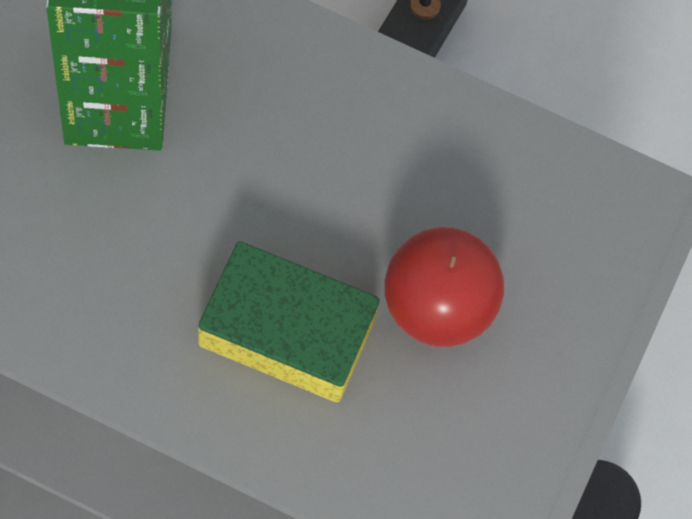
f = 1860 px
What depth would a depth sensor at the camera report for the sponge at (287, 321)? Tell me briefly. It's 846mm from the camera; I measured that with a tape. From what you told me, 846mm.
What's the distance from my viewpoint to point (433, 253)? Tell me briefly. Depth: 840mm.
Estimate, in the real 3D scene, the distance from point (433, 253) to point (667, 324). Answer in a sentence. I get 493mm.
